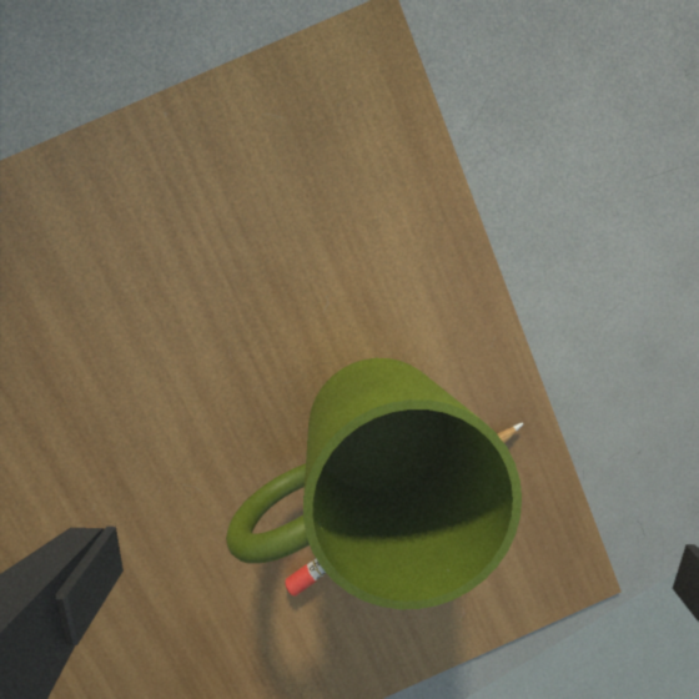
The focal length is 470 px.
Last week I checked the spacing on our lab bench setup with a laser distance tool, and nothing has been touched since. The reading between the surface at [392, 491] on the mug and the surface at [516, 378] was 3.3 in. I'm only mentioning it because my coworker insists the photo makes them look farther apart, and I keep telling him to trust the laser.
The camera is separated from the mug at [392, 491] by 9.2 in.
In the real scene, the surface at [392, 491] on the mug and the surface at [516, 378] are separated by 3.3 in, point to point.
